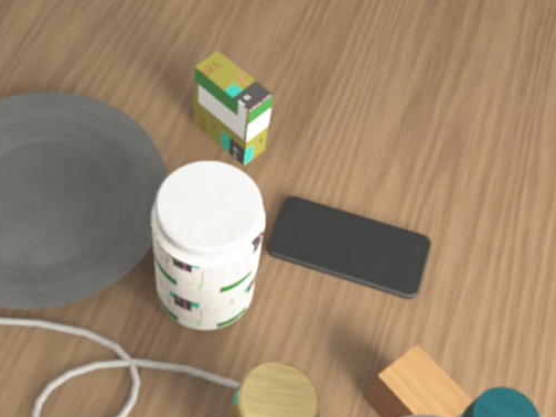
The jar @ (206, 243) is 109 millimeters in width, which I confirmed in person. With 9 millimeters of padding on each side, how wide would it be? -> 127 millimeters
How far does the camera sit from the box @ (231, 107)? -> 929 millimeters
